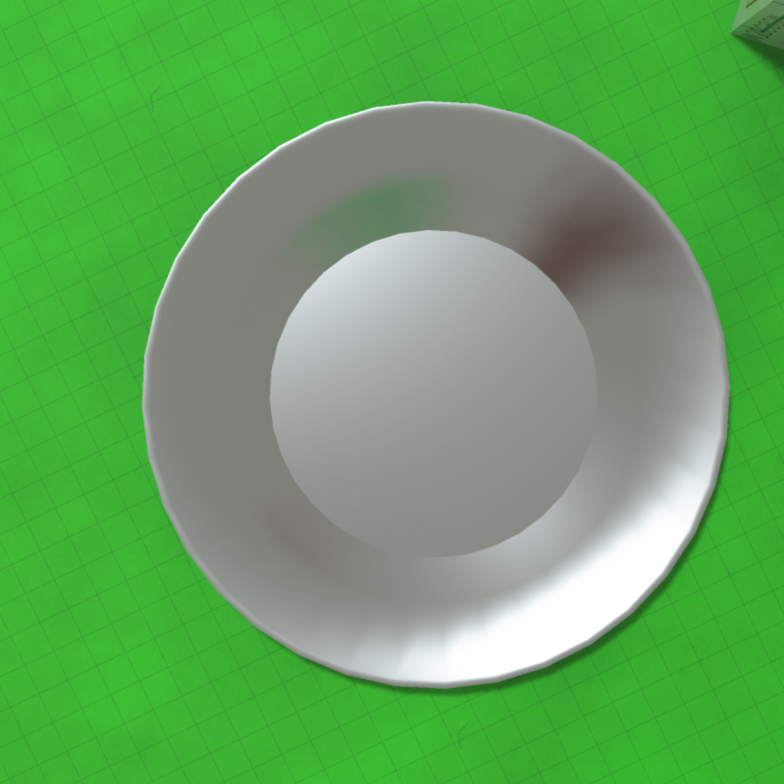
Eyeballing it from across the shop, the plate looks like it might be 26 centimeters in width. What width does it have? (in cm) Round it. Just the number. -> 21
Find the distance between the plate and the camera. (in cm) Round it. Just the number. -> 74
